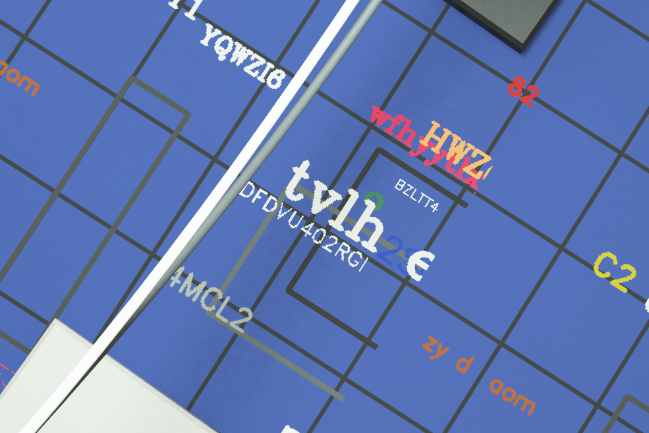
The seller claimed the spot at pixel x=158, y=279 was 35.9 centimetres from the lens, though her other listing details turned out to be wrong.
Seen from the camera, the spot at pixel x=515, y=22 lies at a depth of 85 centimetres.
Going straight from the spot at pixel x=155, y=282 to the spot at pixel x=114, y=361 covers 28.6 centimetres.
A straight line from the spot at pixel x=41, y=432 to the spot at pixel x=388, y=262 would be 16.8 centimetres long.
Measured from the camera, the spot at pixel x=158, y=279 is 55.9 centimetres away.
